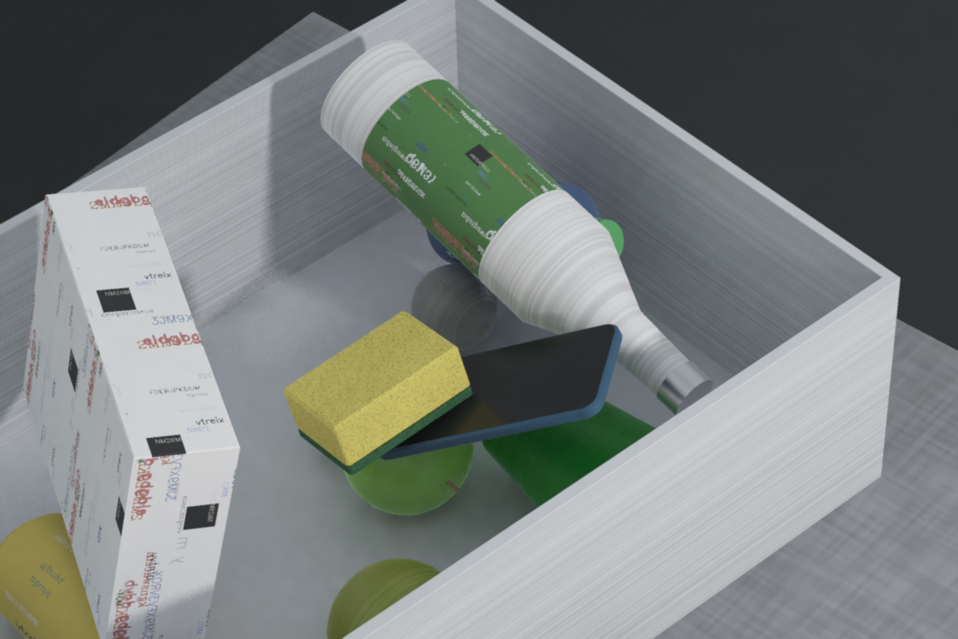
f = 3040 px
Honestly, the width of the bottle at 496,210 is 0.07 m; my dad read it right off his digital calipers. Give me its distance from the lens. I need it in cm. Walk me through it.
Physical span = 7.0 cm, as given
Edge pixels: (480, 281), (565, 191)
Apparent span = sqrt((565 - 480)**2 + (281 - 191)**2) = 124 px
Depth = focal length * physical span / apparent span = 3040 * 7.0 / 124 = 171.6 cm
